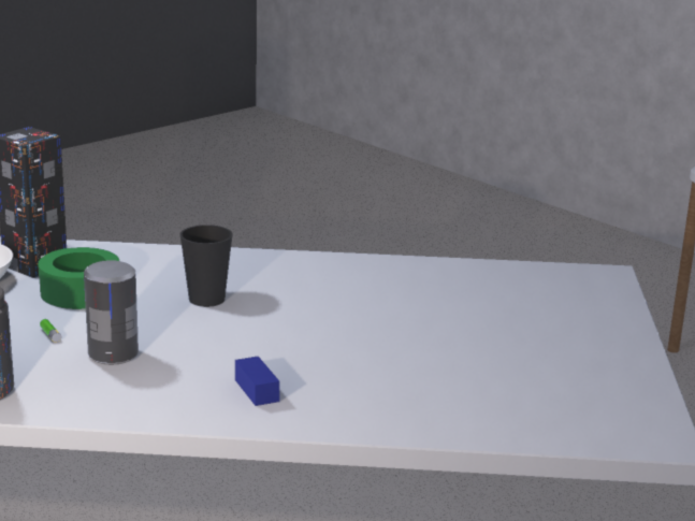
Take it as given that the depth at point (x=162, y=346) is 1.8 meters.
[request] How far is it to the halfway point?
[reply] 0.9 meters
